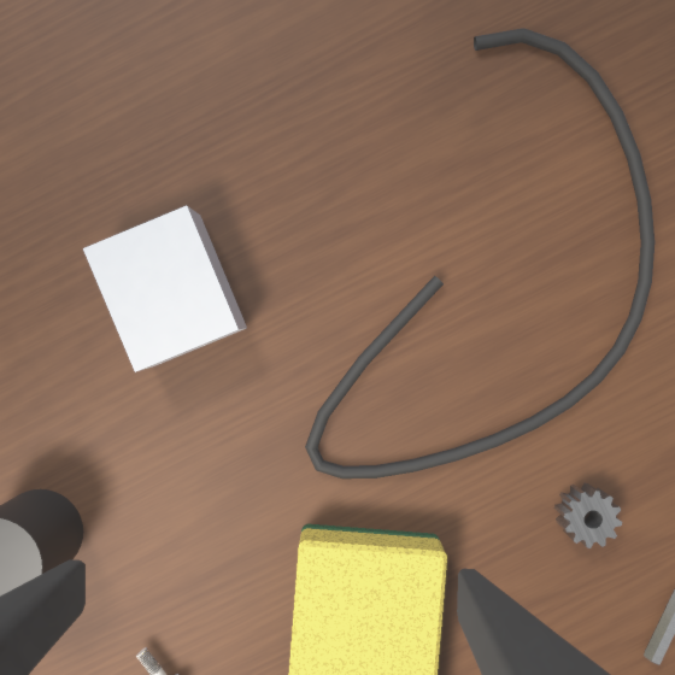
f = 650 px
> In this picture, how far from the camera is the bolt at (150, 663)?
309 mm
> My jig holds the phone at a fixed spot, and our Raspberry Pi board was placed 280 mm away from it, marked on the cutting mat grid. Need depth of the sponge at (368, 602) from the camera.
290 mm
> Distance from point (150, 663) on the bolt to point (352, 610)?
103 mm
